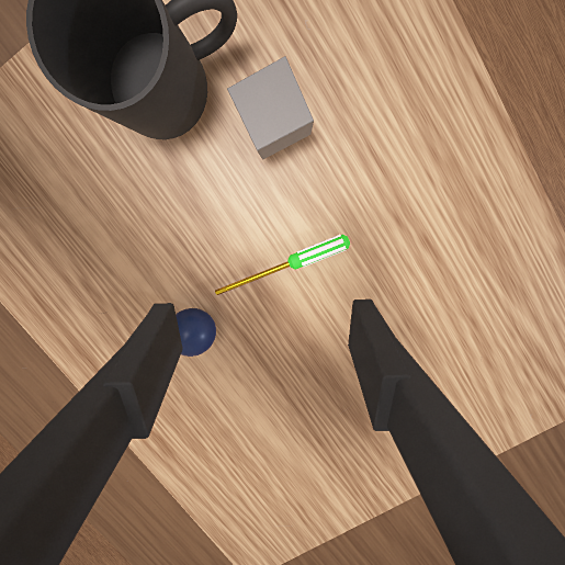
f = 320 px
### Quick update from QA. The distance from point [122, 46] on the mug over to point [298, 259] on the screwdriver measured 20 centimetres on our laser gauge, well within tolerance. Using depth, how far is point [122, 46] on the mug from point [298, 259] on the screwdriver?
No need to estimate: it's 20 centimetres.

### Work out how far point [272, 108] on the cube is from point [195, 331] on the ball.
Straight line: 16.6 centimetres.

